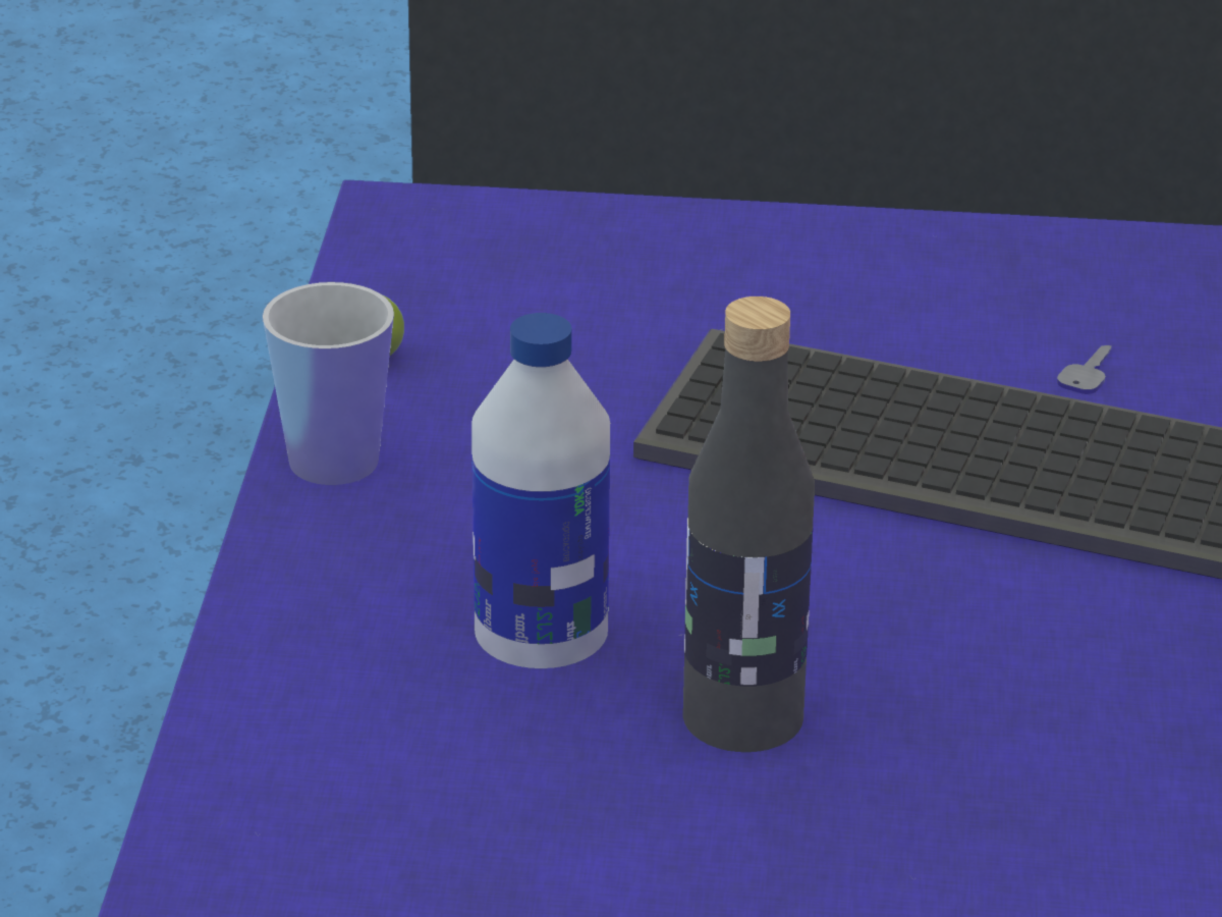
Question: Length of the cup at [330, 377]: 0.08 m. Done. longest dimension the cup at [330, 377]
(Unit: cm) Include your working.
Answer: Actual size ≈ 8.0 cm (given)
Answer: 8.0 cm
